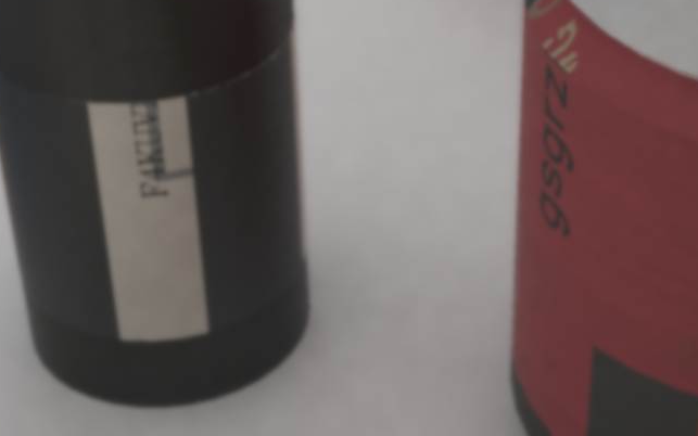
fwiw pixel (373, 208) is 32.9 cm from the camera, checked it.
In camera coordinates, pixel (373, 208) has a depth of 32.9 cm.
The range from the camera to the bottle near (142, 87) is 24.9 cm.
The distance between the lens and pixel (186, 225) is 26.4 cm.
